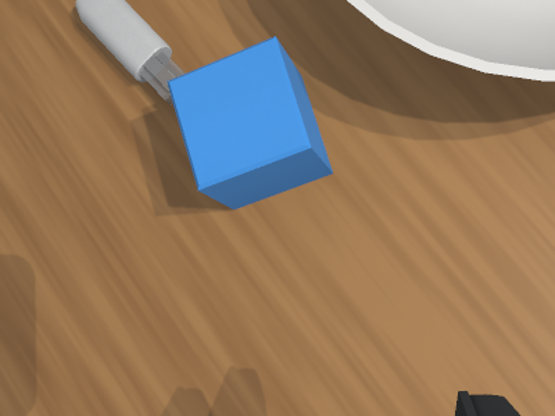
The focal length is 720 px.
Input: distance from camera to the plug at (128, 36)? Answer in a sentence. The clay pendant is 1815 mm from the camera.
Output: Along the camera's viewing axis, the plug at (128, 36) is 268 mm out.
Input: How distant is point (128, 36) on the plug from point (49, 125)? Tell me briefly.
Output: Straight-line distance, point (128, 36) on the plug to point (49, 125): 49 mm.
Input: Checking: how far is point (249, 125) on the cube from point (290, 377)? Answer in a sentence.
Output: Going straight from point (249, 125) on the cube to point (290, 377) covers 86 mm.
